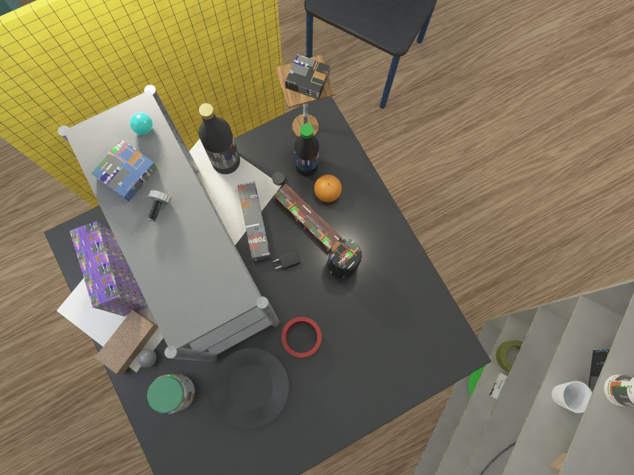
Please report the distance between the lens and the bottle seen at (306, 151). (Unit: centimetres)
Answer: 132.9 cm.
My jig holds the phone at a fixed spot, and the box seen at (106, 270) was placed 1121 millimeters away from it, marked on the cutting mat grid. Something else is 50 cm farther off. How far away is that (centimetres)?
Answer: 162.1 cm.
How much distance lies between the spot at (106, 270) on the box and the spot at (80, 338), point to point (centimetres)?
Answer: 115.3 cm.
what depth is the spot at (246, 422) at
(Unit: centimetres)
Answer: 123.6 cm.
